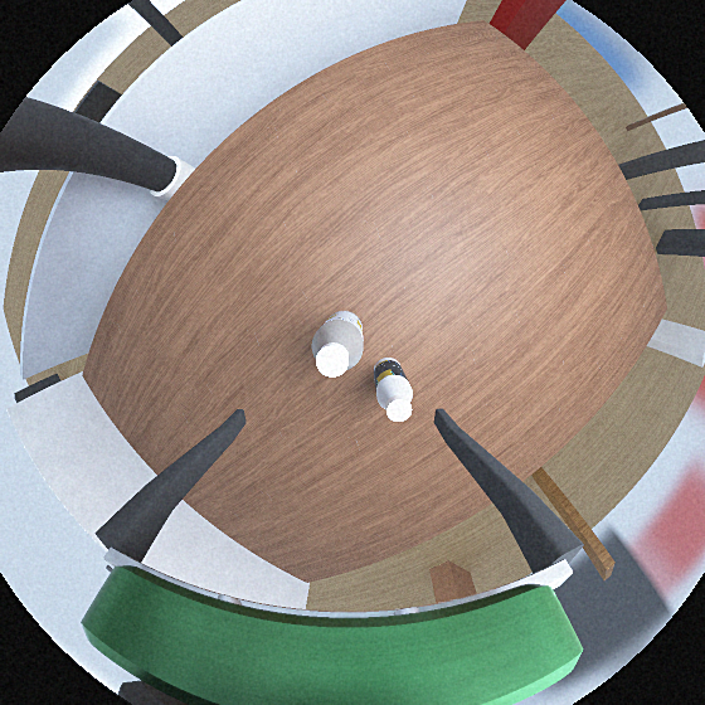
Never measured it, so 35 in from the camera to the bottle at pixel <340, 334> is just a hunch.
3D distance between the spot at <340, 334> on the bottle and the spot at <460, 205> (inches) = 12
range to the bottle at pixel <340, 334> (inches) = 10
